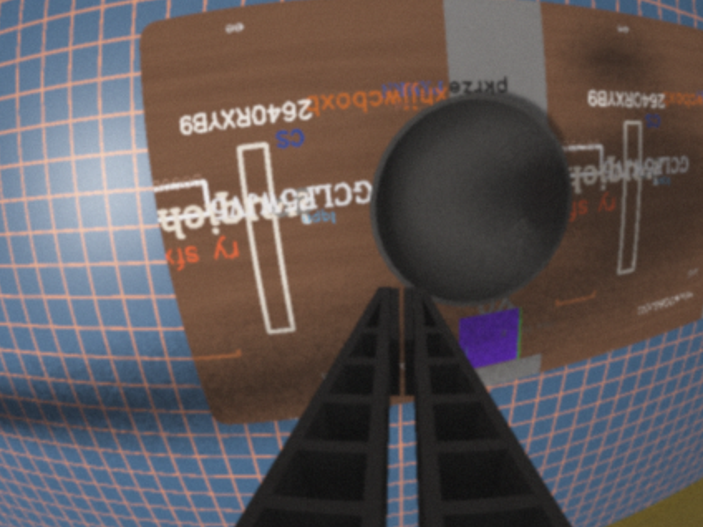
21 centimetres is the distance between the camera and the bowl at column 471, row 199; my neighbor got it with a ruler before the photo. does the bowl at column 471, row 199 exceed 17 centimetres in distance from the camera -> Yes.
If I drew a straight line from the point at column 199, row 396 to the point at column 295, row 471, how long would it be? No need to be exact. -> 21 centimetres.
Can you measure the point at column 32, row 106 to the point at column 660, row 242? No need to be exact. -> 40 centimetres.
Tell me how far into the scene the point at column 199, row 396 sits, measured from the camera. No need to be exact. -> 24 centimetres.
